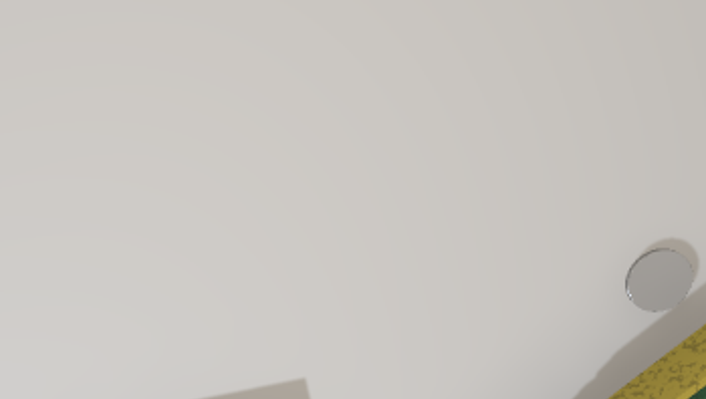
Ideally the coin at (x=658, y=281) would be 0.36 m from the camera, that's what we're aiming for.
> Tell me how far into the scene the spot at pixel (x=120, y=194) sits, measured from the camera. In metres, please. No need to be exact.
Roughly 0.22 m from the viewpoint.
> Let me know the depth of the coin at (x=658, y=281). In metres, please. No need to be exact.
Looks like 0.24 m.
